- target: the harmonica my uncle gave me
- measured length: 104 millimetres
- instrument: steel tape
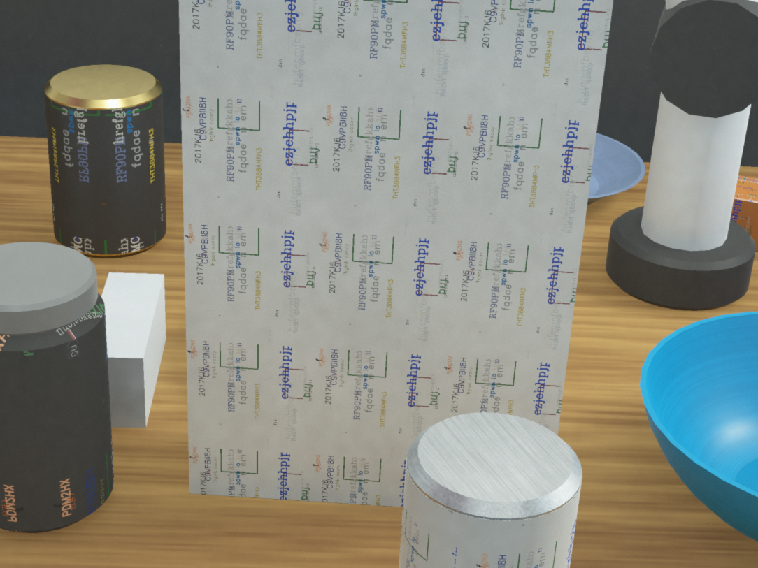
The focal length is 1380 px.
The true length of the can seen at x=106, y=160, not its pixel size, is 126 millimetres.
